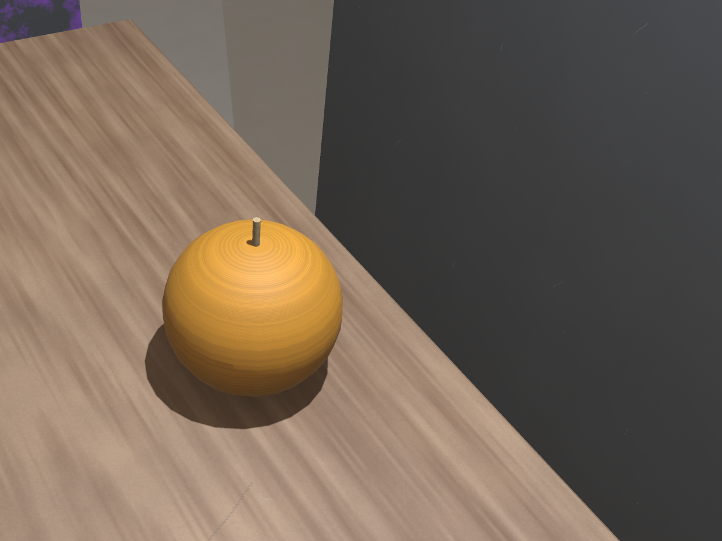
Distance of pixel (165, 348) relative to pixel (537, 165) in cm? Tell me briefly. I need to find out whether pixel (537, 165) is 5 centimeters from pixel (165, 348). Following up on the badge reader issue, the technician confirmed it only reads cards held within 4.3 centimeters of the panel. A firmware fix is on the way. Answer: Around 24.2 centimeters.
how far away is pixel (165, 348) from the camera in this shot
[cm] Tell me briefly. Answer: About 34.3 centimeters.
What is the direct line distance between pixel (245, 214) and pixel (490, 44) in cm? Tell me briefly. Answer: Around 18 centimeters.
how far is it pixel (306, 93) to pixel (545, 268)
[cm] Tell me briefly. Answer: approx 158.9 centimeters
